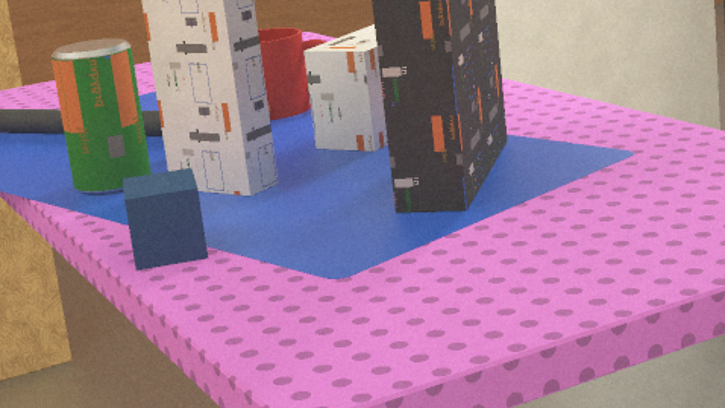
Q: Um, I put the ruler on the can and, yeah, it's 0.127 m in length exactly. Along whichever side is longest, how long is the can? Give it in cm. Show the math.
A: Physical span: about 12.7 cm (as stated)
Answer: 12.7 cm
